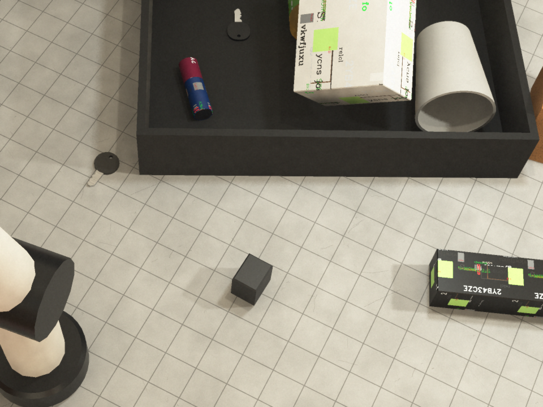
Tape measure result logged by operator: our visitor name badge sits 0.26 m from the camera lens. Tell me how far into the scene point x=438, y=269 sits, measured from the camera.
0.932 m

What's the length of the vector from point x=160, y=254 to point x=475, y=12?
0.482 m

